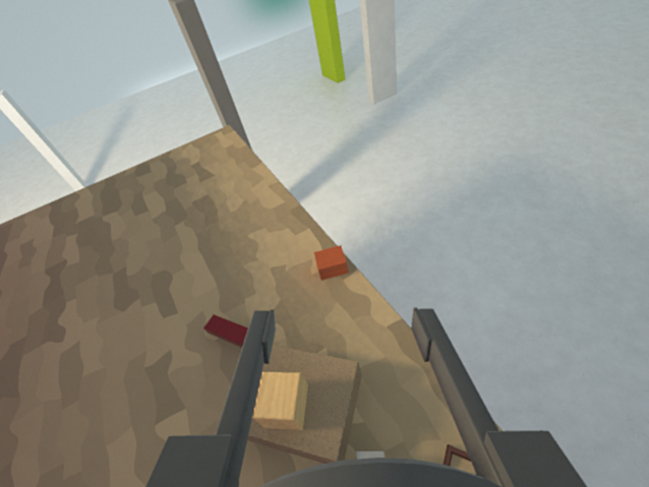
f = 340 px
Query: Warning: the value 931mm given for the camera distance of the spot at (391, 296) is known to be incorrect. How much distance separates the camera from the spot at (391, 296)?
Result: about 1454mm
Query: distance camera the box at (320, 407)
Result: about 380mm
